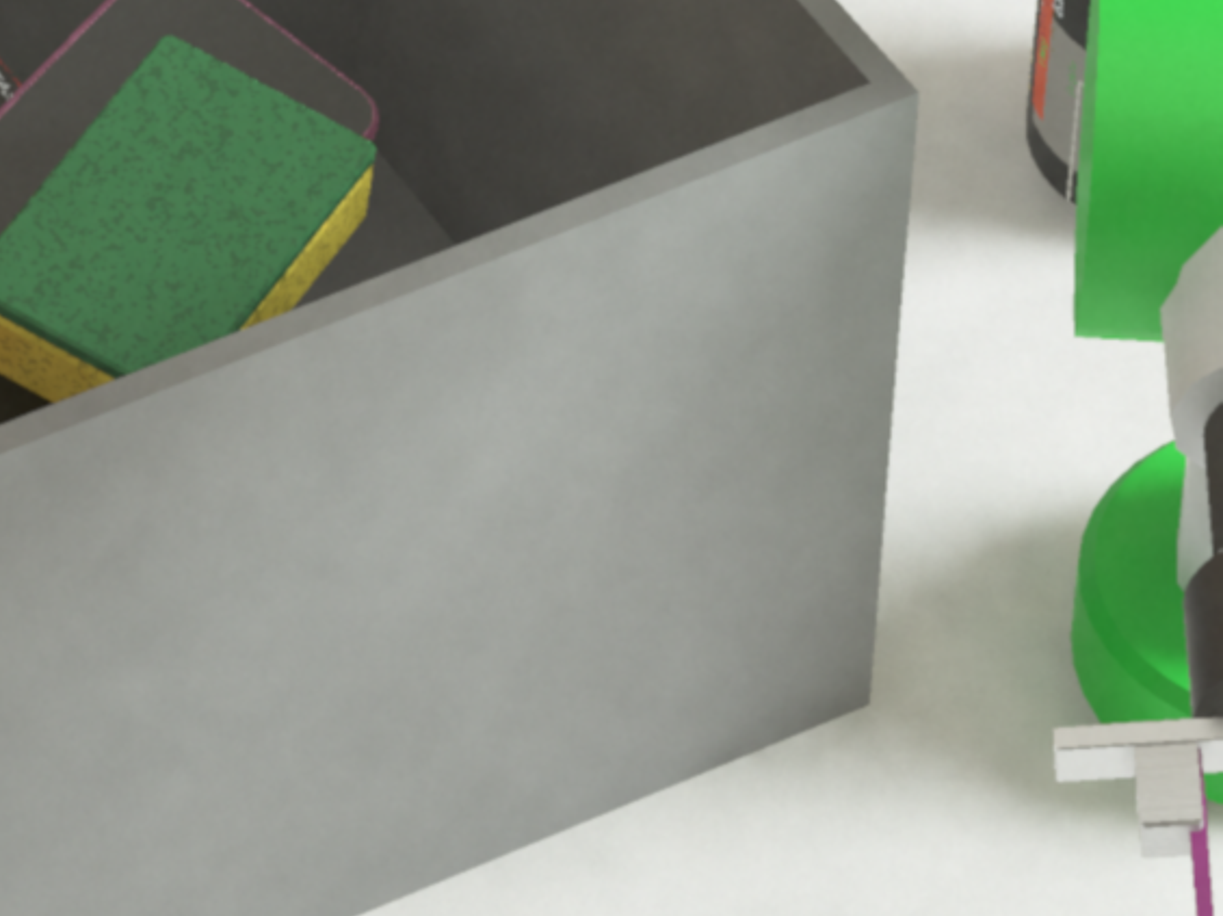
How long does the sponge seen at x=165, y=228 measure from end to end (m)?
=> around 0.1 m
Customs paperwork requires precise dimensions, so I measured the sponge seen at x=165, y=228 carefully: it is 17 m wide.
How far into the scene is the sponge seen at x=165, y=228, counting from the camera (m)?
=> around 2.82 m
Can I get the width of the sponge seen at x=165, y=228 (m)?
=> 17 m can't be right. It looks like about 0.07 m.
